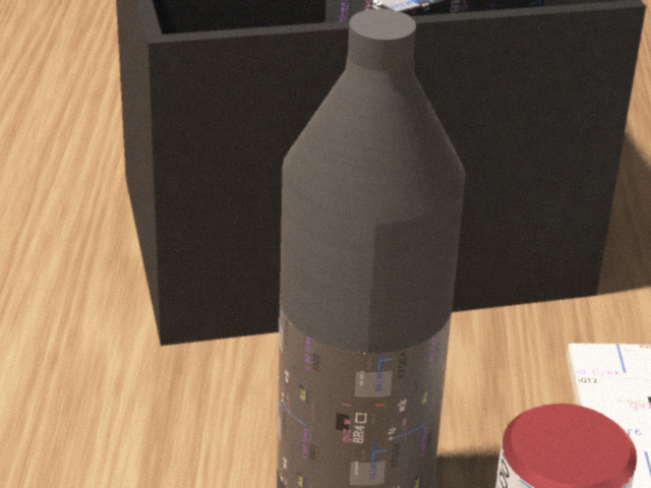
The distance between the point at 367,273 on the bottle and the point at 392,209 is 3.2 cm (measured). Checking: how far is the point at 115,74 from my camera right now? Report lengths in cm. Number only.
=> 112.4
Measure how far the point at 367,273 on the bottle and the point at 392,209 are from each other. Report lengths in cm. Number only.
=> 3.2
